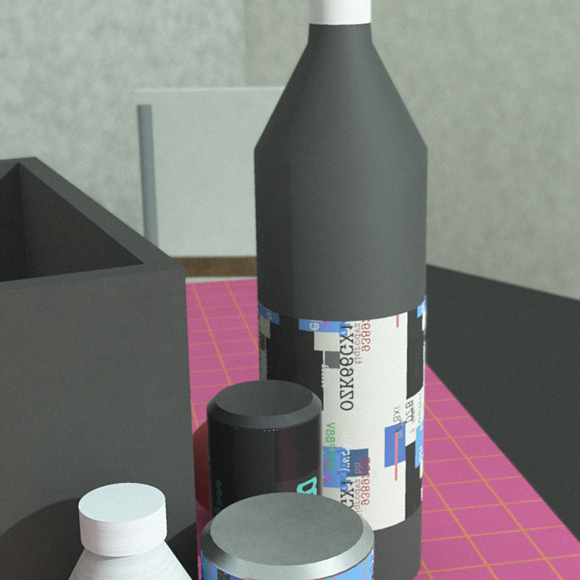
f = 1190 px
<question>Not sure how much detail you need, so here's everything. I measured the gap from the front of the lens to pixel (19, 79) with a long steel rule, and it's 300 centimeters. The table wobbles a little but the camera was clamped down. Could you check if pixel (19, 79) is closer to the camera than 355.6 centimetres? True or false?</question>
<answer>True</answer>
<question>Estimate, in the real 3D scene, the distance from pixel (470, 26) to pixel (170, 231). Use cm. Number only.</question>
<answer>137.3</answer>
